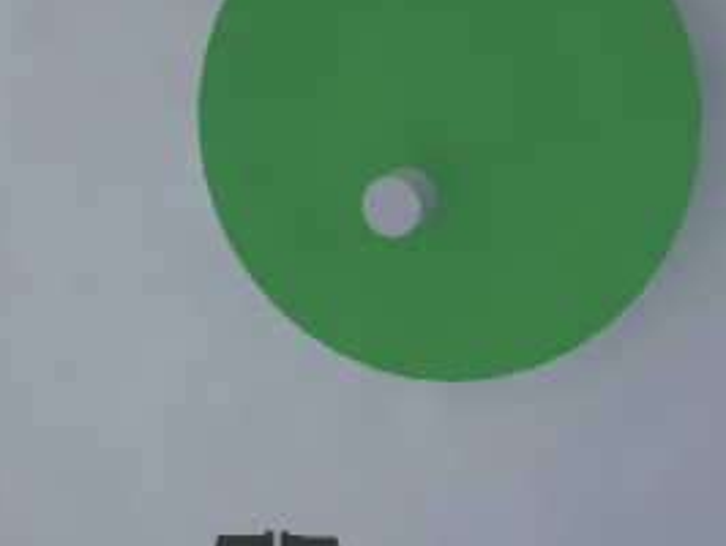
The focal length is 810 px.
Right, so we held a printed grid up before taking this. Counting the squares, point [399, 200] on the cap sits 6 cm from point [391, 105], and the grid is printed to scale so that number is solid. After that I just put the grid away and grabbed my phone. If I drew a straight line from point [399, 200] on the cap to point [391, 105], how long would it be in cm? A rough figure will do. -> 6
